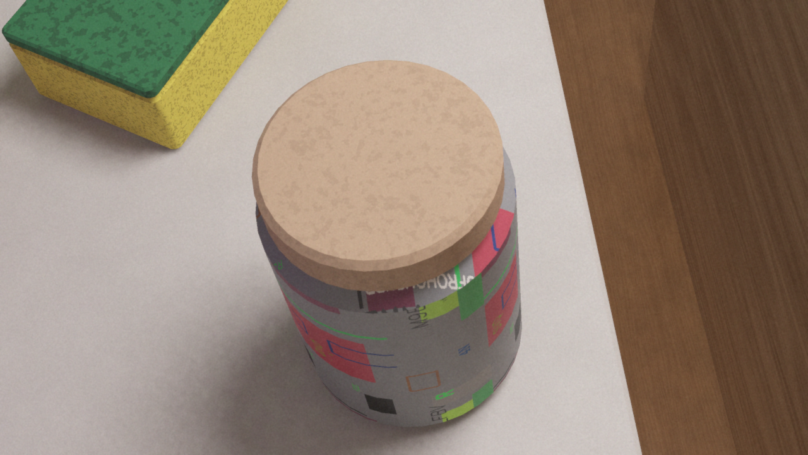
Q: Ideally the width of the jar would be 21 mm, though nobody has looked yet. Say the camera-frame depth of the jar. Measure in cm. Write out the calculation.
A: Real size ≈ 6.9 cm
Edges: (279, 285), (516, 200)
Size in the image = √((516 - 279)² + (285 - 200)²) = 252 px
Focal length ≈ 1160 px
Depth = focal length × real size / size in the image = 1160 × 6.9 / 252 = 31.8 cm
